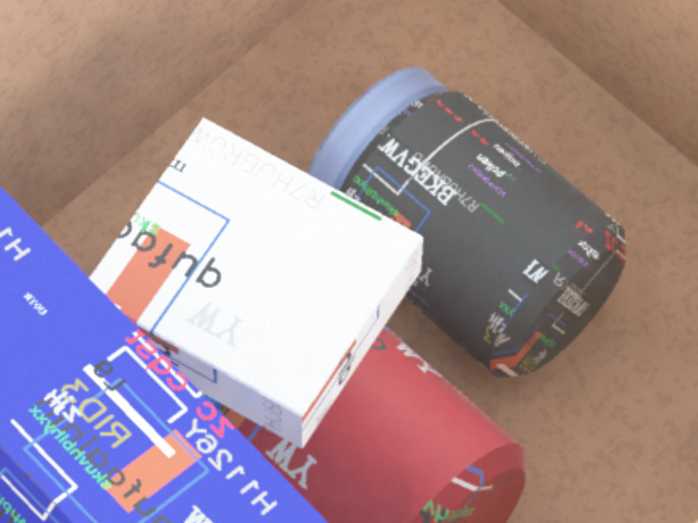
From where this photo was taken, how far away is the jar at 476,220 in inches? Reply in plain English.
Close to 51.2 inches.
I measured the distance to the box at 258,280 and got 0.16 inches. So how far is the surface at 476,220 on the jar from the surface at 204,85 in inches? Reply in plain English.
About 6 inches.
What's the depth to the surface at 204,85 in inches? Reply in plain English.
55.2 inches or so.
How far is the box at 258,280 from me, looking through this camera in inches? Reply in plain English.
I think there's been a mix-up: it looks like 47.7 inches, not 0.16 inches.
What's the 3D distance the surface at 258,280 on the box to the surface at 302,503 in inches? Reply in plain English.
My estimate is 4.3 inches.
